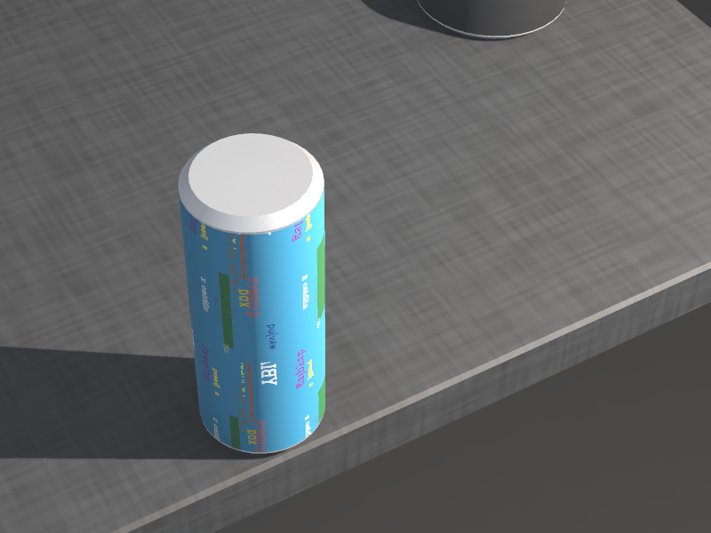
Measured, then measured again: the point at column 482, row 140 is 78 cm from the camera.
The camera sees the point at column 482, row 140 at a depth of 78 cm.
